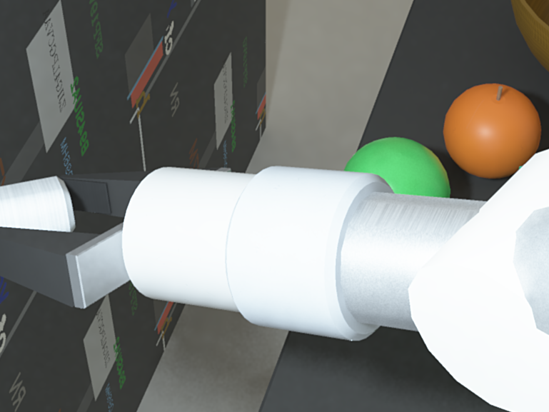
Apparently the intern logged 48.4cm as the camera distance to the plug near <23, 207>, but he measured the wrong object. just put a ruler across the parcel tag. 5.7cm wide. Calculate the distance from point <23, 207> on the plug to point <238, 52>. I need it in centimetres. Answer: The distance is about 89.9cm.
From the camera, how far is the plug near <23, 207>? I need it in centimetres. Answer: About 55.7cm from the camera.
